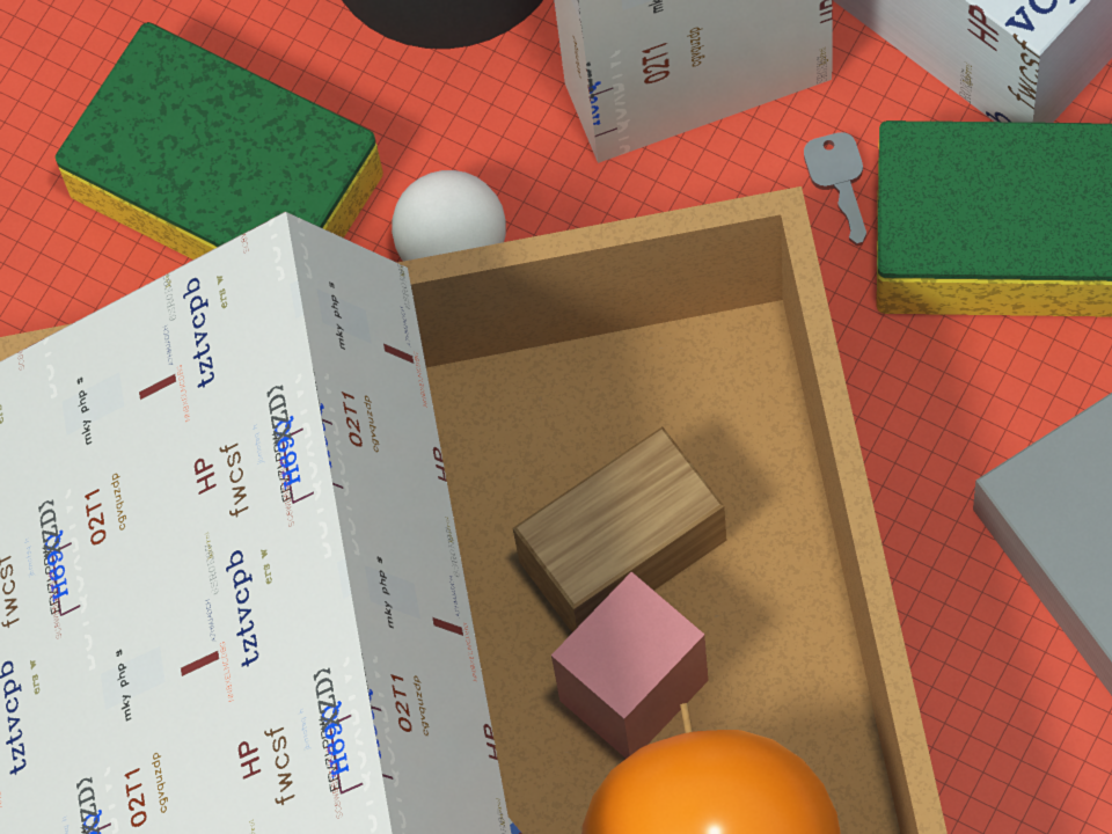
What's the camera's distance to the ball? 1.42 m
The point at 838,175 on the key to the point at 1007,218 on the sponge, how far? 0.07 m
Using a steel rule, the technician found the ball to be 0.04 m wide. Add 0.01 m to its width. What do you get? 0.05 m
